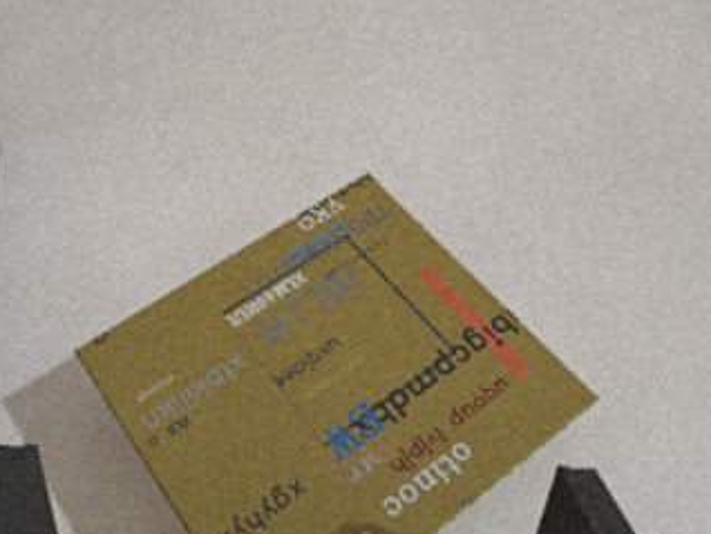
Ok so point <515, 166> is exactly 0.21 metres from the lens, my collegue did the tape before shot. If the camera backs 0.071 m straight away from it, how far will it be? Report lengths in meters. 0.281 m
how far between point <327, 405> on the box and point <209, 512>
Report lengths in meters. 0.035 m
